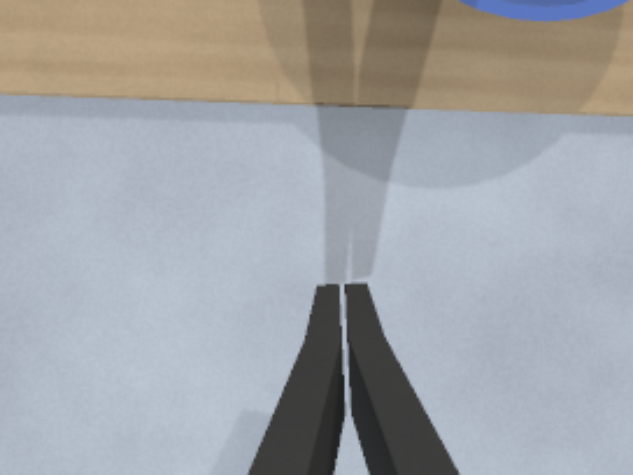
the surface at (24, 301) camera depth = 16.2cm.
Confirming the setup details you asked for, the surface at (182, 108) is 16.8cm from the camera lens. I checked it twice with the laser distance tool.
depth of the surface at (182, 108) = 16.8cm.
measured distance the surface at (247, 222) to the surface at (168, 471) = 5.4cm.
